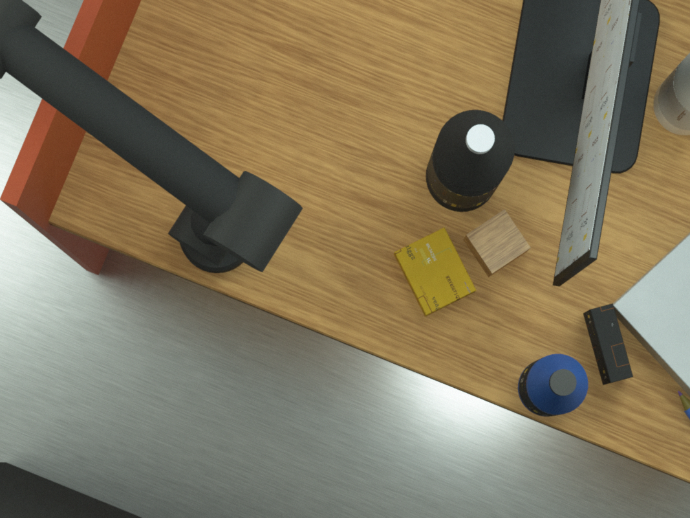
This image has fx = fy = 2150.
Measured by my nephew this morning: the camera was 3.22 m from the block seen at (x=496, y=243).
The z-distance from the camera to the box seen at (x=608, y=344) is 3.19 m.
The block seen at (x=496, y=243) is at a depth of 3.22 m.
